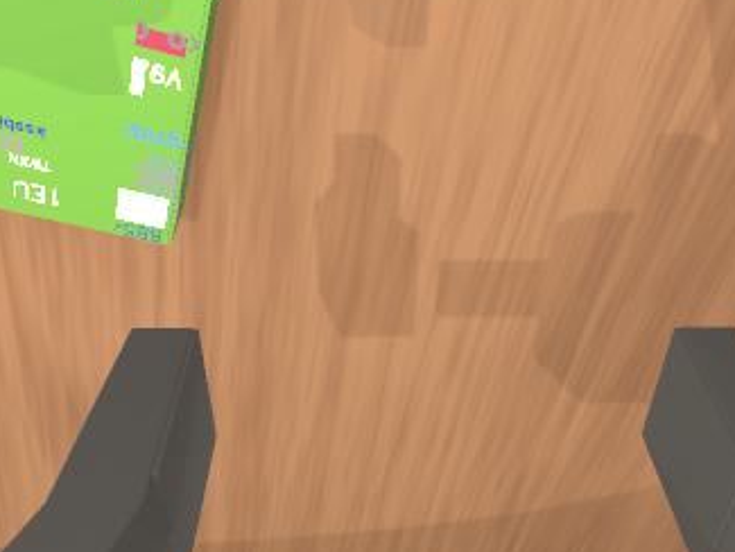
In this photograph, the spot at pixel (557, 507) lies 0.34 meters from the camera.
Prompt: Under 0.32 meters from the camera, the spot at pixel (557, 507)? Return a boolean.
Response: False

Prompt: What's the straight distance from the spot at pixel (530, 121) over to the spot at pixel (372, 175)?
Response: Straight line: 0.05 meters.

